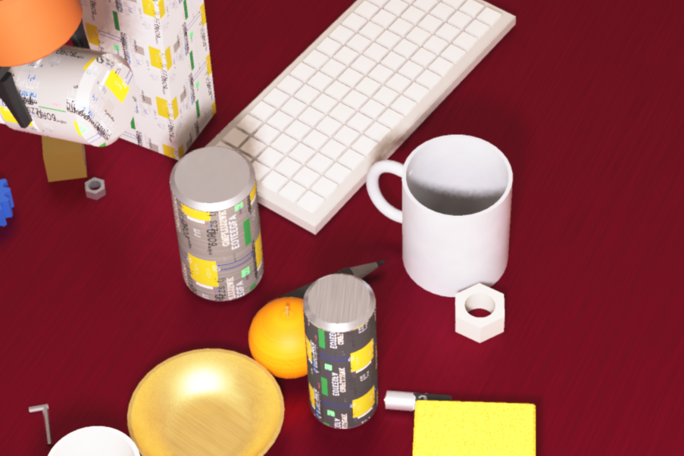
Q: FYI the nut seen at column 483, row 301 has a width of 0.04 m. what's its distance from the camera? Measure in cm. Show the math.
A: Physical size = 4.0 cm (given)
Edges: (455, 313), (504, 313)
Size in the image = 504 − 455 = 49 px
Focal length ≈ 2010 px
Depth = focal length × physical size / size in the image = 2010 × 4.0 / 49 = 164.1 cm
